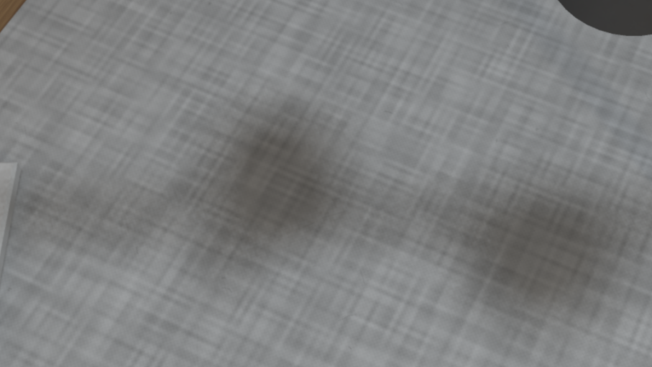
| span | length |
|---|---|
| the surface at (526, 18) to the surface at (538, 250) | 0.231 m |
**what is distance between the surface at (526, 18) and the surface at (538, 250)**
0.231 m

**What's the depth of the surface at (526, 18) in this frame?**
1.039 m

